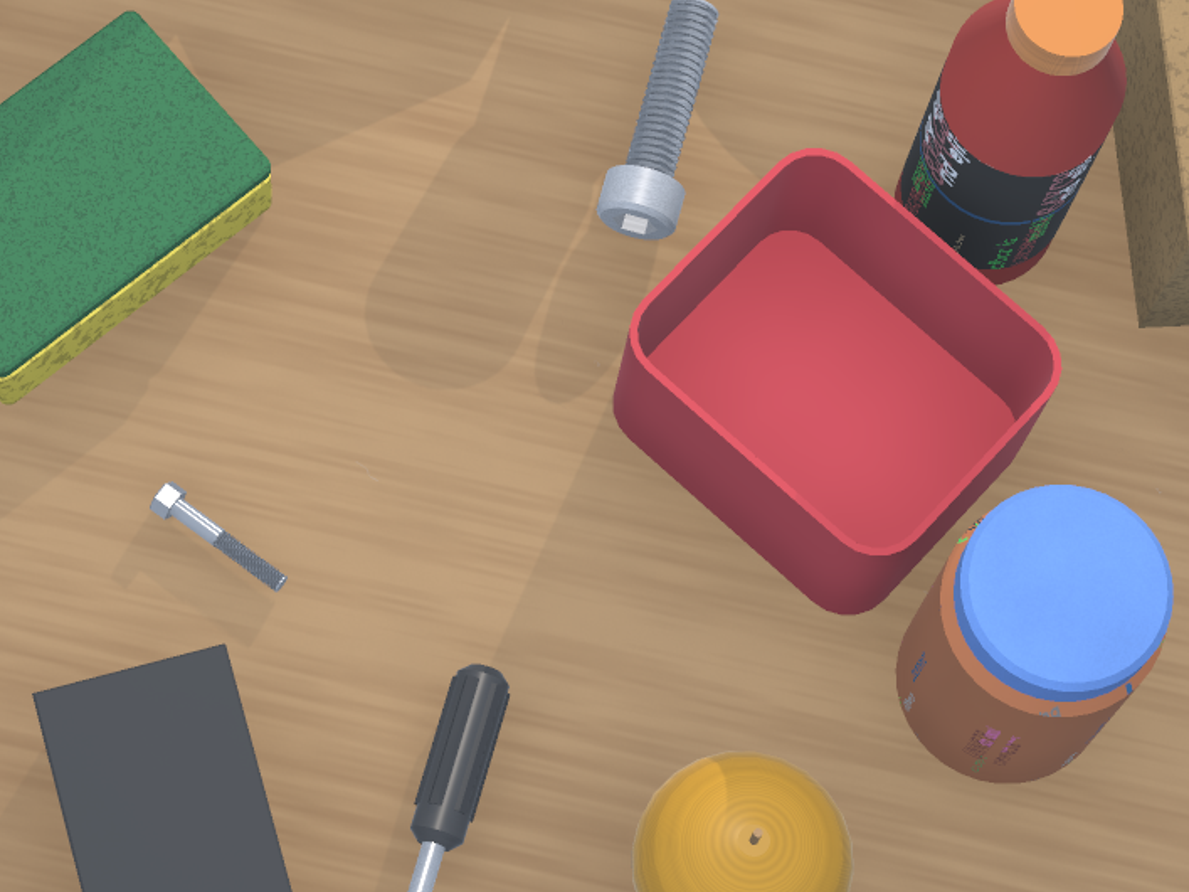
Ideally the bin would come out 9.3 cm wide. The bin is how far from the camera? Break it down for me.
Physical size ≈ 11.0 cm
Endpoints: (689, 252), (972, 504)
Size in the image = √((972 - 689)² + (504 - 252)²) = 379 px
Focal length ≈ 3700 px
Depth = focal length × physical size / size in the image = 3700 × 11.0 / 379 = 107.4 cm
